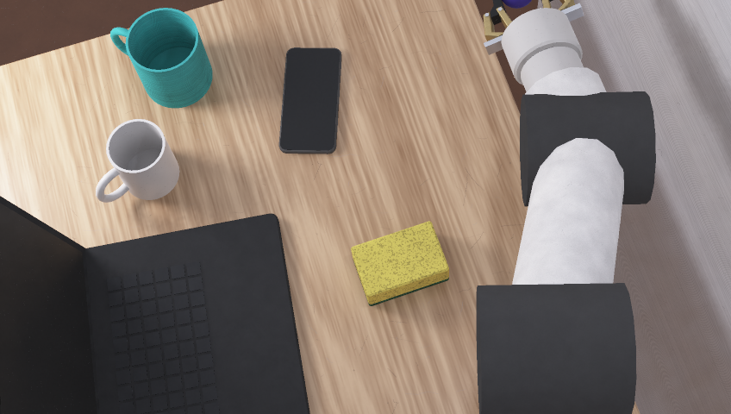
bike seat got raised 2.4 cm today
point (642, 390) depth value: 191.3 cm
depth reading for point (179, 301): 138.6 cm
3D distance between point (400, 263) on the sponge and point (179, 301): 26.1 cm
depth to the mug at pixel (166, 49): 152.6 cm
